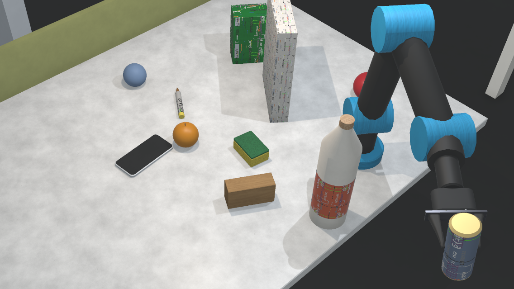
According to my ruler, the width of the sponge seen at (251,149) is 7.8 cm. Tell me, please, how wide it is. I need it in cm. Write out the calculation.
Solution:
Physical size ≈ 7.8 cm (your figure)
No estimate is needed, so the answer is 7.8 cm.
